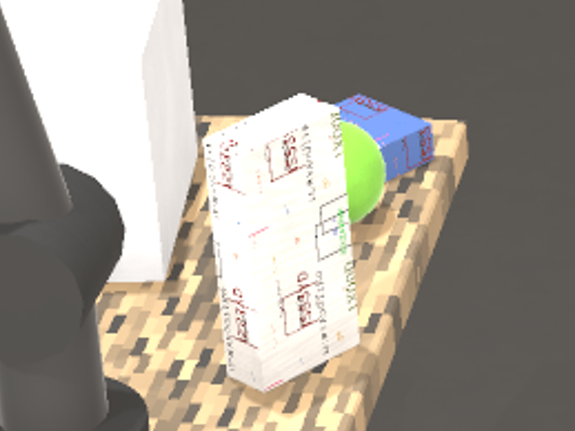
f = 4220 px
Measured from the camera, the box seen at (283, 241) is 2.76 m away.
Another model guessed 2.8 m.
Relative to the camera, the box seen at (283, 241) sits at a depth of 2.76 m.
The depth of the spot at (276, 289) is 2.77 m.
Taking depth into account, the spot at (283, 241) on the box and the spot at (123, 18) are 0.36 m apart.
